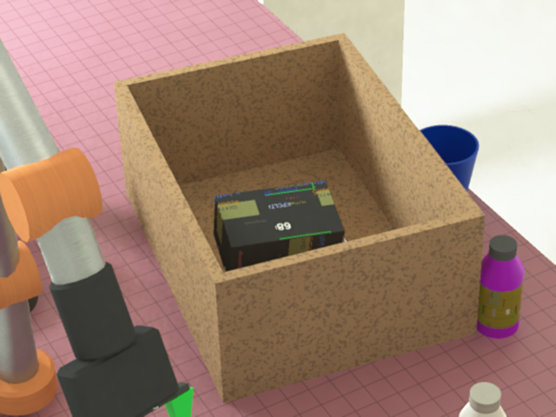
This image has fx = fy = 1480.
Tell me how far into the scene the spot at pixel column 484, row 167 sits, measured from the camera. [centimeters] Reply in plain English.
About 322.2 cm from the camera.

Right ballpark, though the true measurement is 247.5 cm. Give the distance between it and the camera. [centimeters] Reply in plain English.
247.5 cm from the camera.

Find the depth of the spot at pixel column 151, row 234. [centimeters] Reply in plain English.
That's 136.7 cm.

